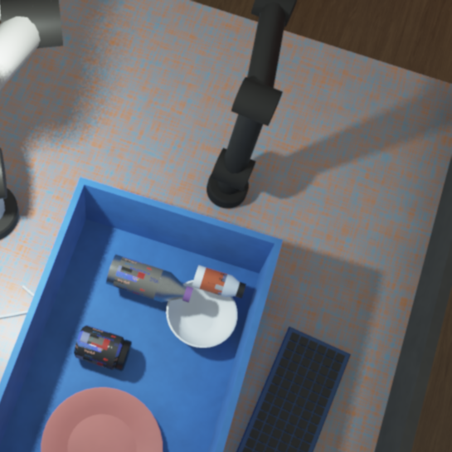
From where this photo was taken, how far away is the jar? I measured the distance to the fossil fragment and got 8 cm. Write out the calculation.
Physical size: about 6.4 cm
Edge pixels: (97, 364), (107, 332)
Size in pixels = sqrt((107 - 97)^2 + (364 - 332)^2) = 34 px
Focal length: about 830 px
Depth = focal length * physical size / size in pixels = 830 * 6.4 / 34 = 156.2 cm
